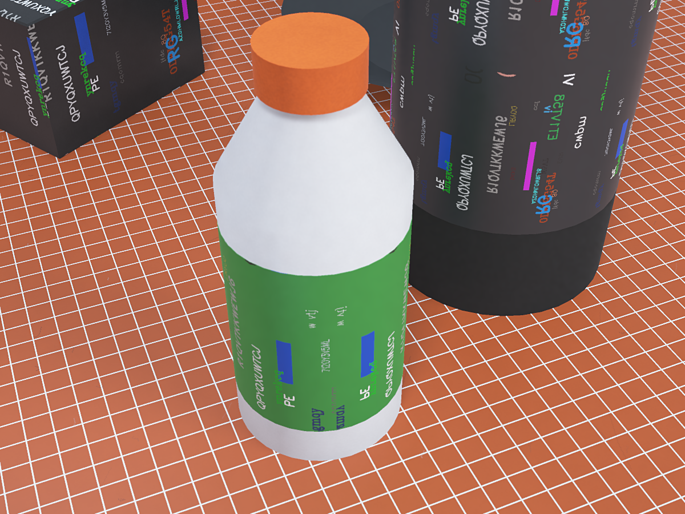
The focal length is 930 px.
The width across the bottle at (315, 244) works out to 5.4 cm.
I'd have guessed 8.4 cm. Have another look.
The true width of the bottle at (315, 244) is 5.4 cm.
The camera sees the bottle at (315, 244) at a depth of 24.1 cm.
